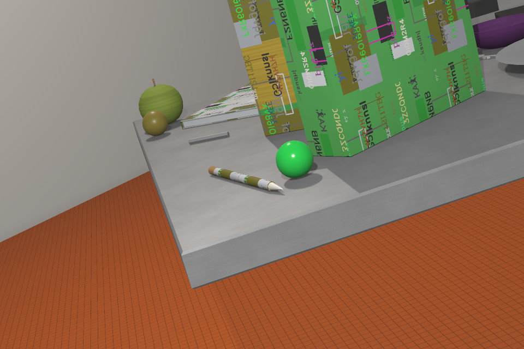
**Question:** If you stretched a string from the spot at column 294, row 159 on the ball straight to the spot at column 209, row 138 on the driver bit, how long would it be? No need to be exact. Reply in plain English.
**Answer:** Roughly 30 centimetres in a straight line.

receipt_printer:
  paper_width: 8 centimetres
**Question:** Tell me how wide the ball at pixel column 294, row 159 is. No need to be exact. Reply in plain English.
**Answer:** About 3 centimetres across.

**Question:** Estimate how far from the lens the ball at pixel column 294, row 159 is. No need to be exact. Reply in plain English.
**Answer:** 67 centimetres, roughly.

